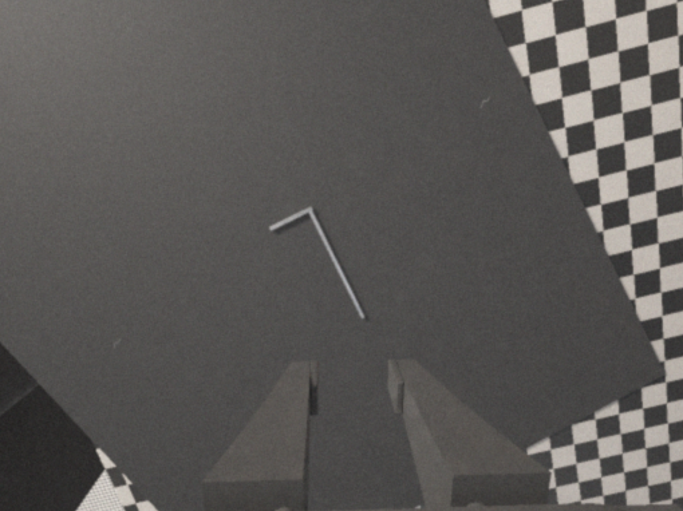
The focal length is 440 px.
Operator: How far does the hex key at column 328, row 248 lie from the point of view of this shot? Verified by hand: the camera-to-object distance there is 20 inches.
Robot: It's 20 inches away.
